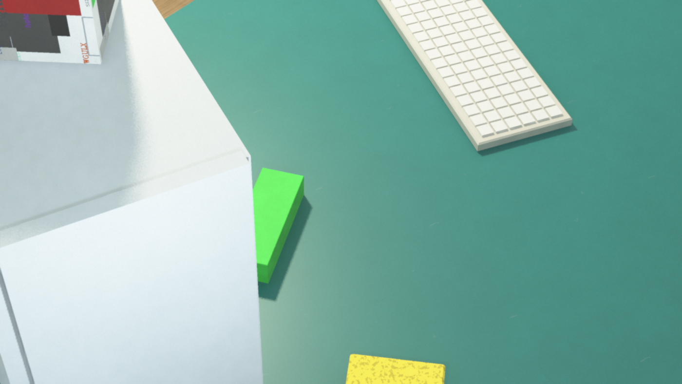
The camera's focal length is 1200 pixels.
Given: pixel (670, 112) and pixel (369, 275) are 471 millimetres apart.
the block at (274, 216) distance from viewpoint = 1346 millimetres.
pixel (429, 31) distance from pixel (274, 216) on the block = 397 millimetres.
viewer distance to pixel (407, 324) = 1285 millimetres.
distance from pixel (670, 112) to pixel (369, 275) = 471 millimetres.
